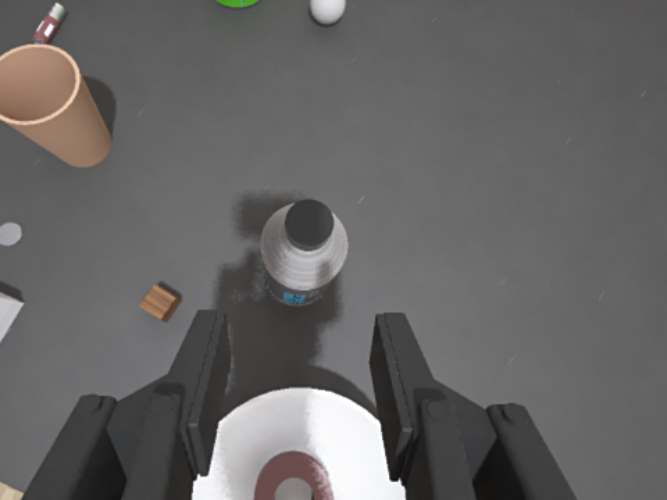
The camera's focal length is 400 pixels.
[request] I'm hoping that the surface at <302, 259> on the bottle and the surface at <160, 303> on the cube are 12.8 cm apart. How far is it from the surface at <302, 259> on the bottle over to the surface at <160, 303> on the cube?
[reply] That's roughly 15.9 cm.
